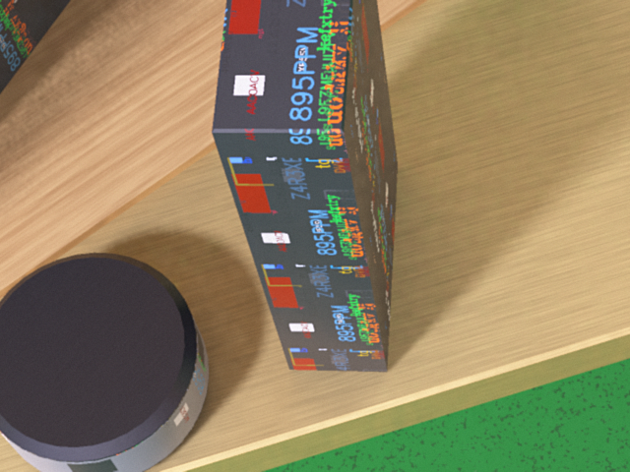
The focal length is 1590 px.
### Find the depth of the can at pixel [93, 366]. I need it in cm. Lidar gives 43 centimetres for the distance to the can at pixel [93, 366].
43 centimetres.

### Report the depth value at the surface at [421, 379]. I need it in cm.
44.5 centimetres.

